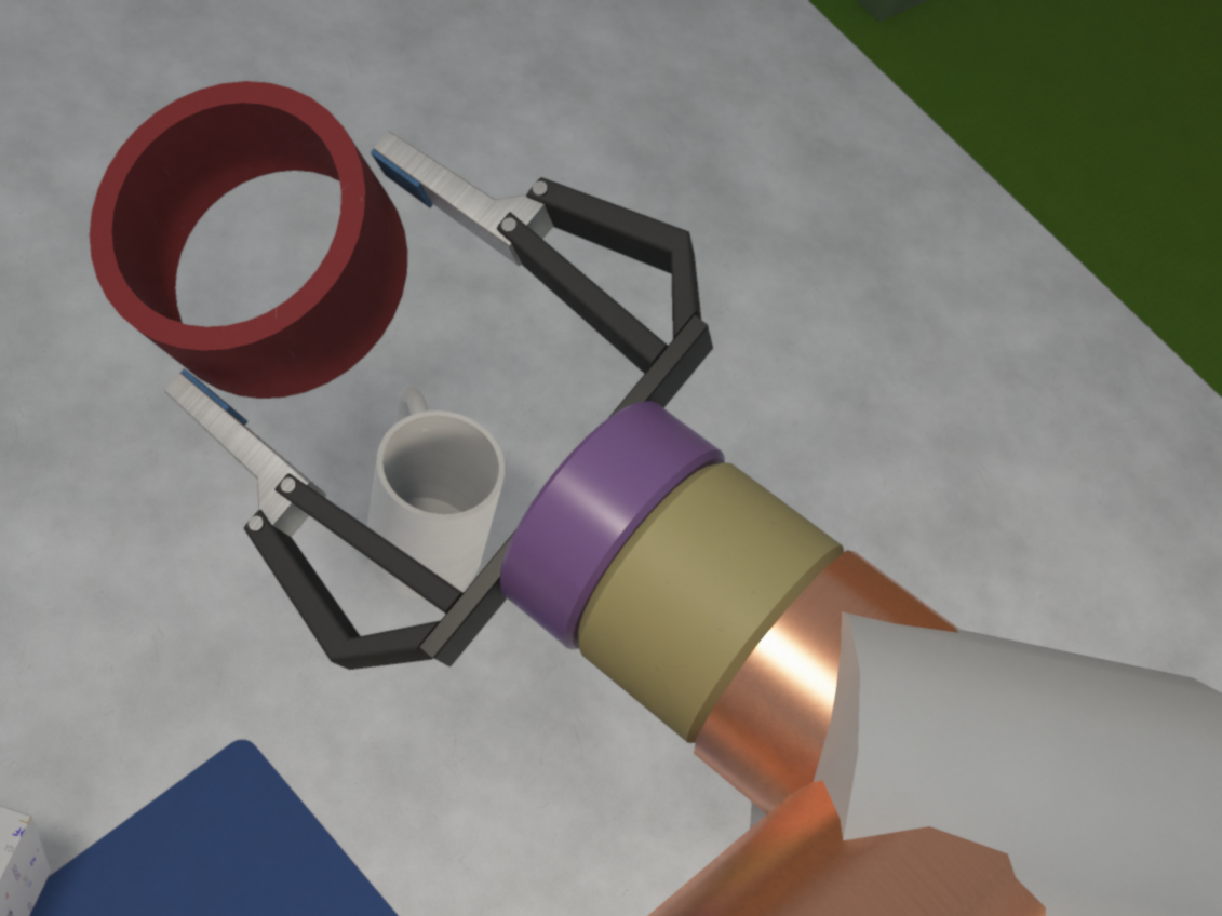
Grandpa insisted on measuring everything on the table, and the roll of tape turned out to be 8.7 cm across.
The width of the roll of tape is 8.7 cm.
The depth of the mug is 70.9 cm.
